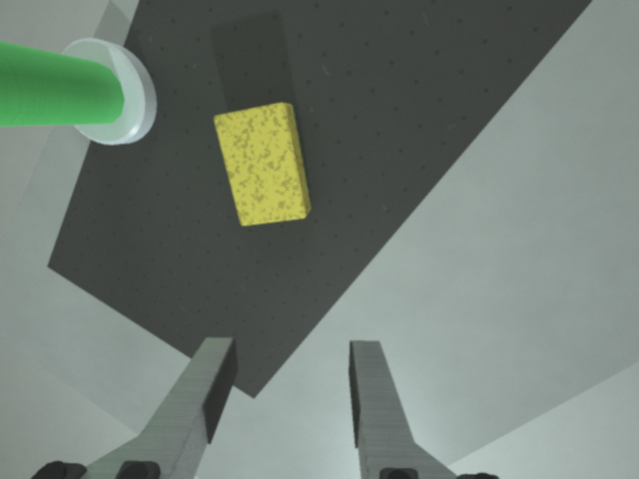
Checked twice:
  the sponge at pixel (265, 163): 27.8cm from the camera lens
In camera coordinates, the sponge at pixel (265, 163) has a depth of 27.8cm.
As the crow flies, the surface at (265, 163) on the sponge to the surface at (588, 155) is 27.3cm.
